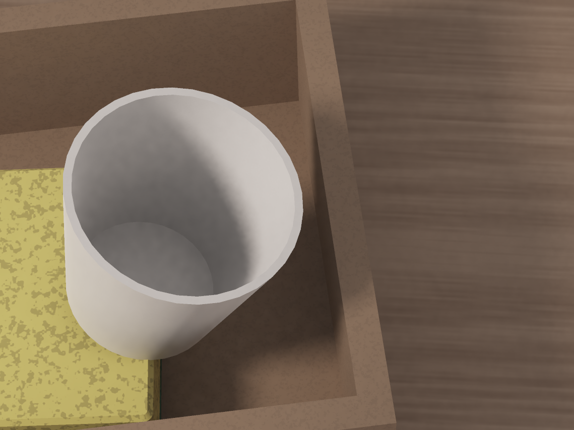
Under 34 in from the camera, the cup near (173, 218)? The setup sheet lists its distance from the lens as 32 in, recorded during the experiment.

Yes.

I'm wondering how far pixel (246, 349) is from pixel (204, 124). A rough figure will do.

Around 5 in.

